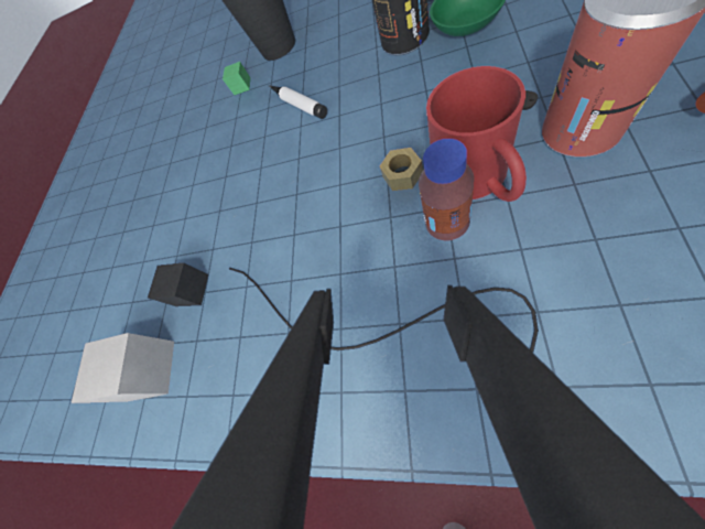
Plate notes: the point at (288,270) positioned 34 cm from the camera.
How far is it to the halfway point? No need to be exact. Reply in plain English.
It works out to 17 cm.
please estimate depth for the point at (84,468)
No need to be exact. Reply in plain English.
That's 137 cm.
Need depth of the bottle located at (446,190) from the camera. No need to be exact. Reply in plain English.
23 cm.
